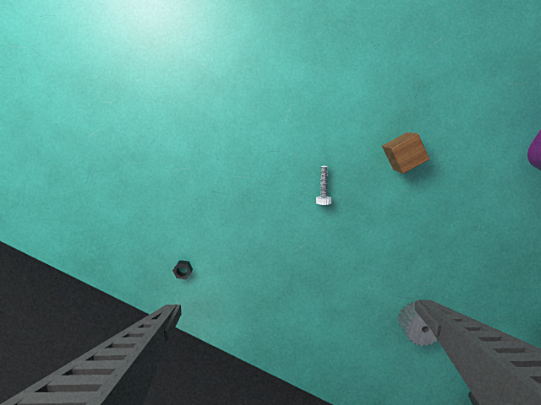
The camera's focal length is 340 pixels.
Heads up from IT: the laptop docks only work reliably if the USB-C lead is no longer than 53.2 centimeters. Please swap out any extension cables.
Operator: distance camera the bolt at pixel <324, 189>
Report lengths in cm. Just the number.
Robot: 31
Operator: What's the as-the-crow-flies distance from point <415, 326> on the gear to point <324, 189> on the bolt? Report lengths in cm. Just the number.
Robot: 16.7
